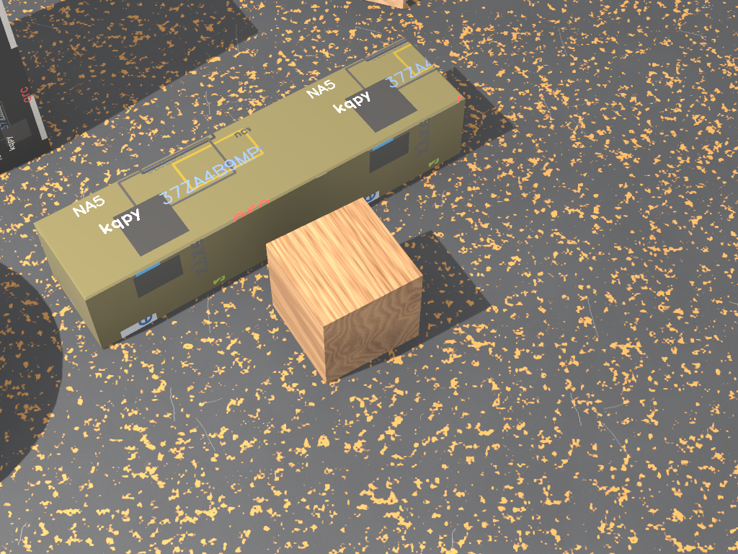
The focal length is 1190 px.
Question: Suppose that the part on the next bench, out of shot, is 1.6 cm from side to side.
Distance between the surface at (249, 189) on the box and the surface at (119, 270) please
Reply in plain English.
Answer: Around 6.5 cm.

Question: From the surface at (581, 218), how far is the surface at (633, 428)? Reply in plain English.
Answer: roughly 10.6 cm

